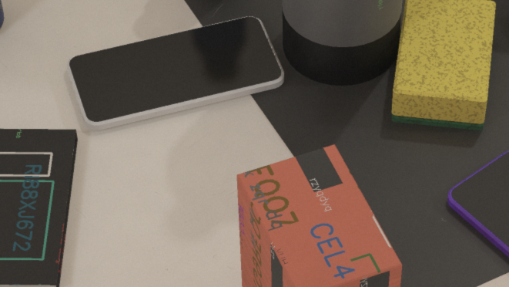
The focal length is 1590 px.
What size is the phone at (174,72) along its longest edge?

151 millimeters

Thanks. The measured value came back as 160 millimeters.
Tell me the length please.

160 millimeters

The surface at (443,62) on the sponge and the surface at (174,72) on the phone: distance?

210 millimeters

